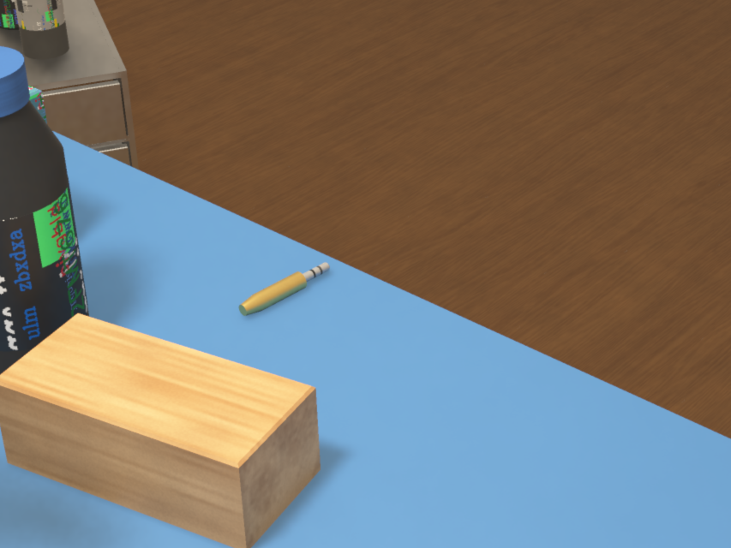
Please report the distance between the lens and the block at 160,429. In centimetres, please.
Approximately 44.4cm.

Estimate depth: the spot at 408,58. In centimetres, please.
Approximately 302.9cm.

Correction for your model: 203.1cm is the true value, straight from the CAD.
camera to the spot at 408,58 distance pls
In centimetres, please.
203.1cm.

